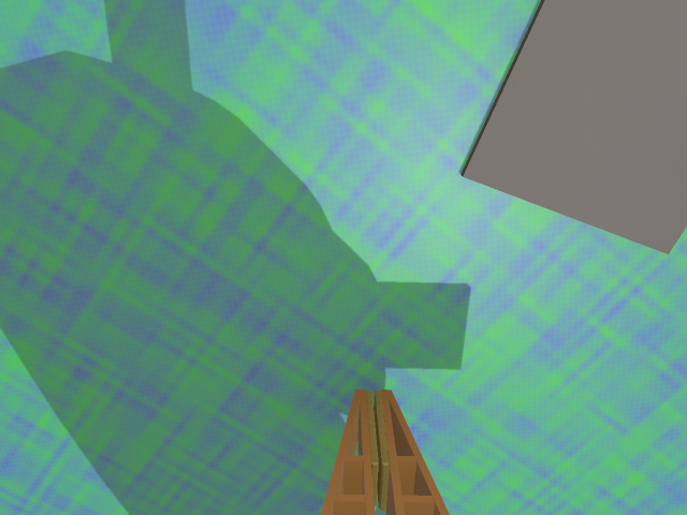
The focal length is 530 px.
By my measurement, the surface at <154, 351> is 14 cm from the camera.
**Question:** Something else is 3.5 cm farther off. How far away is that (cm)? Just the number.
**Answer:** 17.5

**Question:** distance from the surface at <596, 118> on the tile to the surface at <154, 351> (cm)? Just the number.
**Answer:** 12.1

